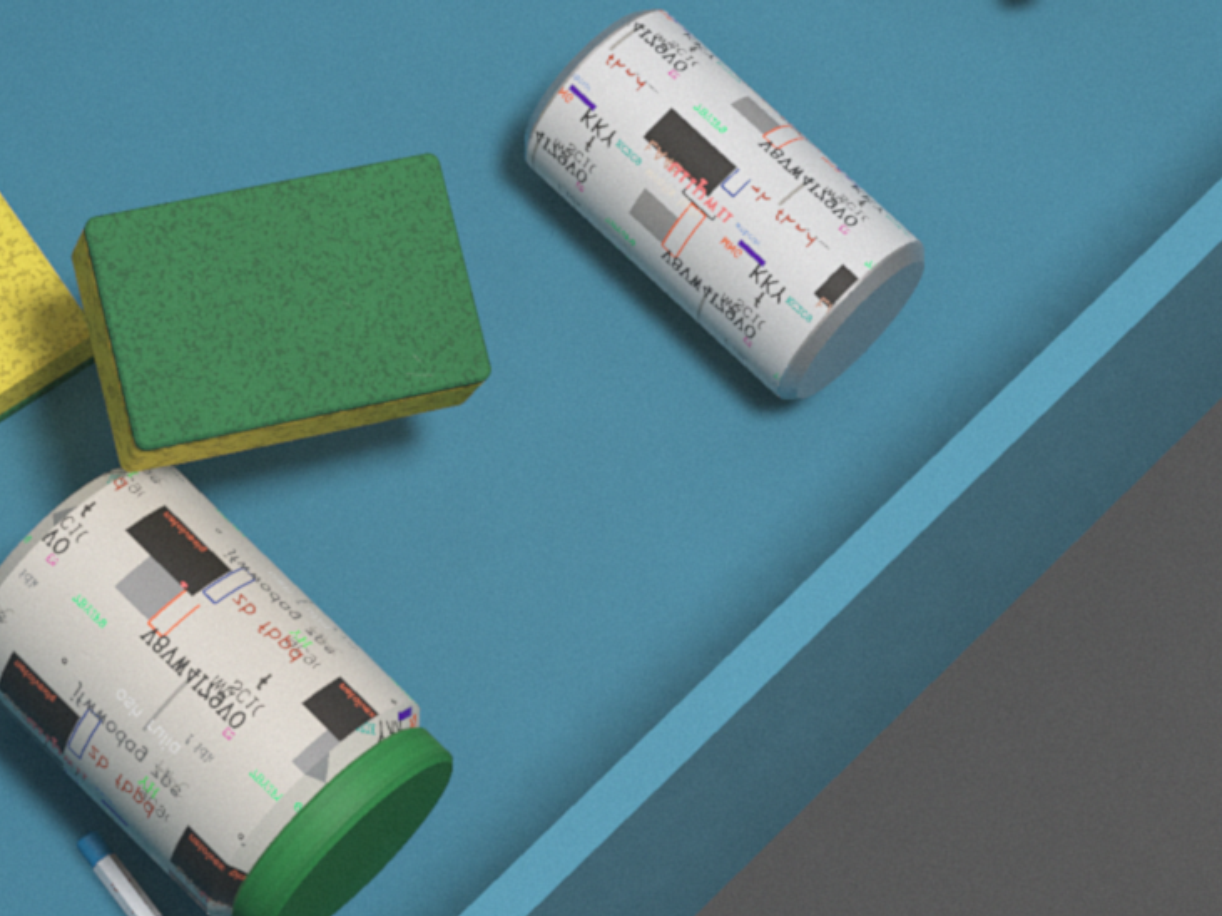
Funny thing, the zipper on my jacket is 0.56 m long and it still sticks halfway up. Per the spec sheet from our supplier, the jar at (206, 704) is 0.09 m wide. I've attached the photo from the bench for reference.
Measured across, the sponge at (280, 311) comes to 0.08 m.
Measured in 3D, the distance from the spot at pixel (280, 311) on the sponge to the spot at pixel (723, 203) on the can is 0.15 m.
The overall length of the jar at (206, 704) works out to 0.15 m.
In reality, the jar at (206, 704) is 0.09 m wide.
